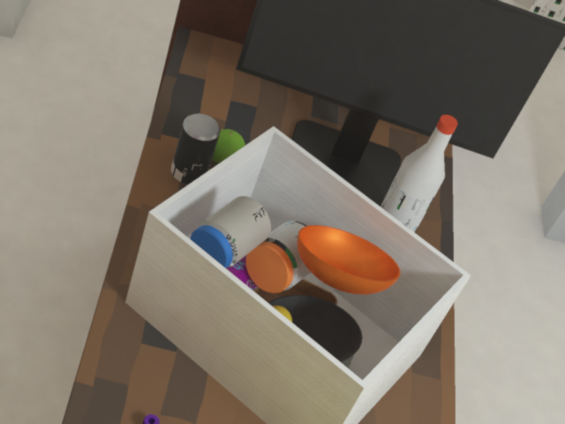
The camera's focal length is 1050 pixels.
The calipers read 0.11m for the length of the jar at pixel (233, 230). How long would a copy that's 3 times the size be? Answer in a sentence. That comes to 0.33m.
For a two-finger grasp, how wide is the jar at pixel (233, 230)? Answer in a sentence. The span of the jar at pixel (233, 230) from edge to edge is 0.08m.
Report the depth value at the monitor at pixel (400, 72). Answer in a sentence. Seen from the camera, the monitor at pixel (400, 72) lies at a depth of 1.82m.
